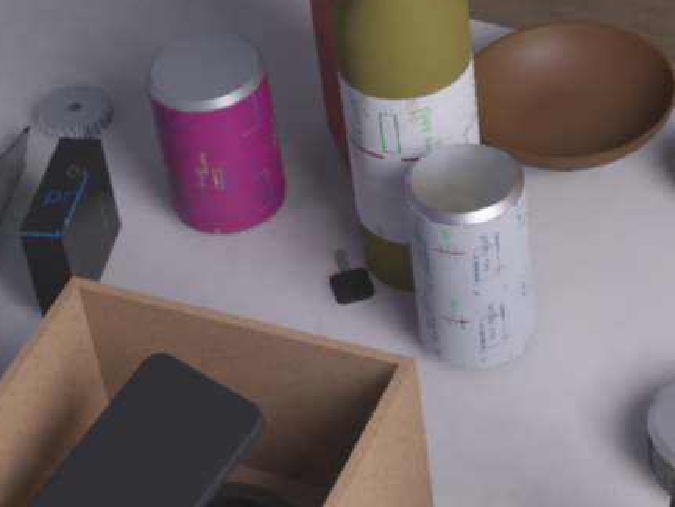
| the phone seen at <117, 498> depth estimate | 1.037m |
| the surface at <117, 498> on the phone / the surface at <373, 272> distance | 0.3m |
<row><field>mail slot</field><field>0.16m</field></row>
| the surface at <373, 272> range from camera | 1.284m |
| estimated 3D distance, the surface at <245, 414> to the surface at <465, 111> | 0.248m |
